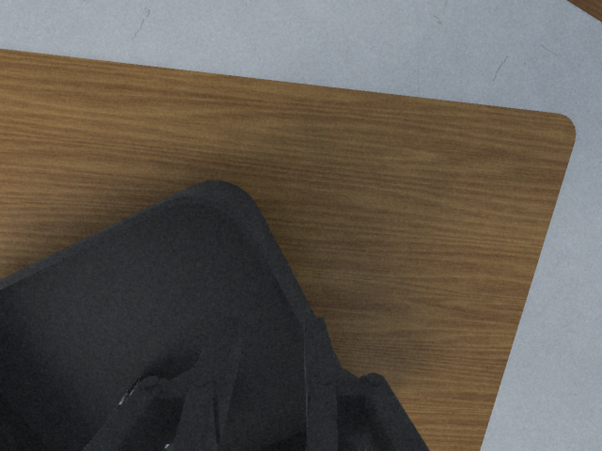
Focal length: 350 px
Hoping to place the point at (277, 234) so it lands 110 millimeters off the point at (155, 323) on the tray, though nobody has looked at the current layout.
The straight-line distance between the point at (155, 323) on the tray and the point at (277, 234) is 88 millimeters.
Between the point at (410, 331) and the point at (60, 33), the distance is 240 millimeters.
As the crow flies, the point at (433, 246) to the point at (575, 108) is 99 millimeters.
